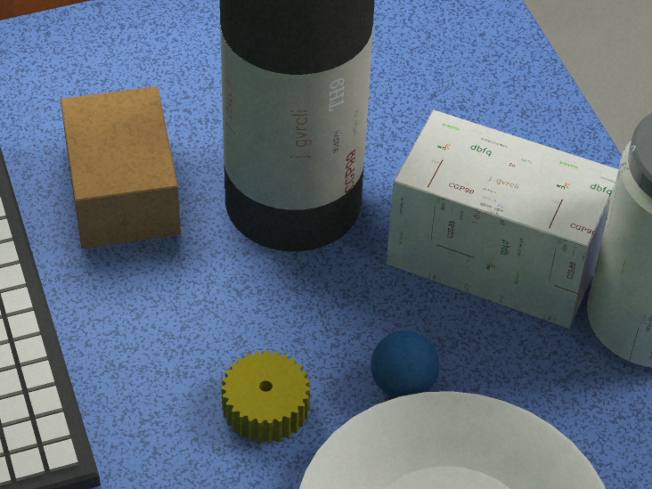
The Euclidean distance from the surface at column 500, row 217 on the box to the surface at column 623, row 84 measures 1358 millimetres.
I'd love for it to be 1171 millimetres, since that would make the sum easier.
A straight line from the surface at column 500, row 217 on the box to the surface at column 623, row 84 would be 1358 millimetres long.
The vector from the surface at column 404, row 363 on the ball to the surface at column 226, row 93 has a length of 189 millimetres.
